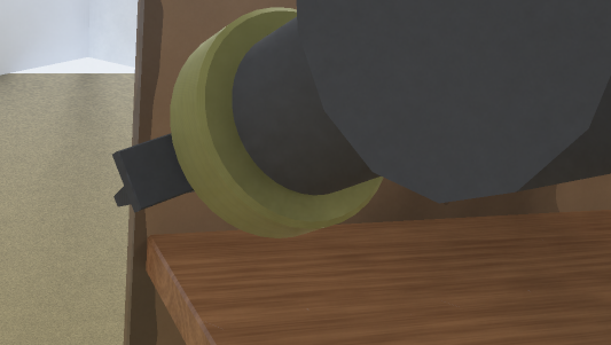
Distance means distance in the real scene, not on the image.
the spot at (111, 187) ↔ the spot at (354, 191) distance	112.2 inches.
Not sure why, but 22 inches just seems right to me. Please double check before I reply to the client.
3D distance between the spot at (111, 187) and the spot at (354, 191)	112.2 inches.
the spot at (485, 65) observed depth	8.2 inches.
